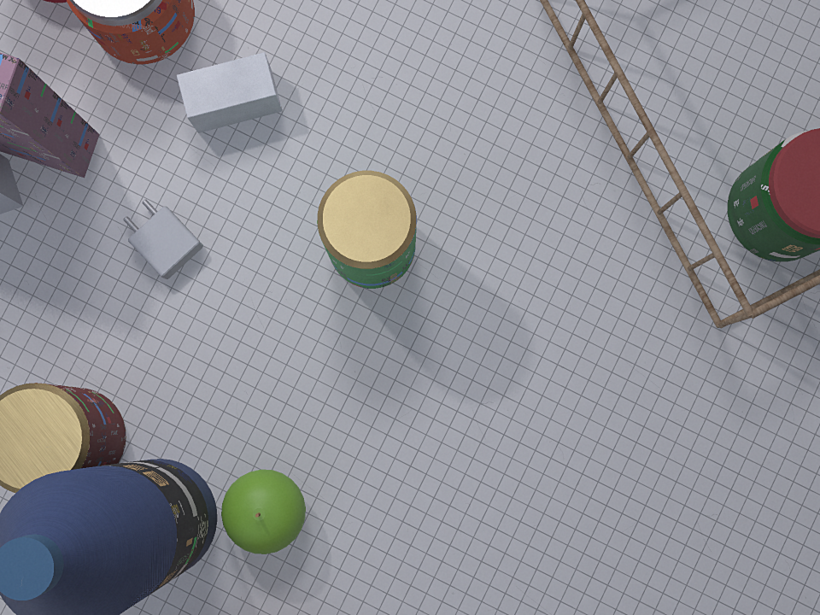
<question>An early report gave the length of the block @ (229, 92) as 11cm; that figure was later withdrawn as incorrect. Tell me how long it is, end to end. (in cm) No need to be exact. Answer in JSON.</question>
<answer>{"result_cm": 7}</answer>
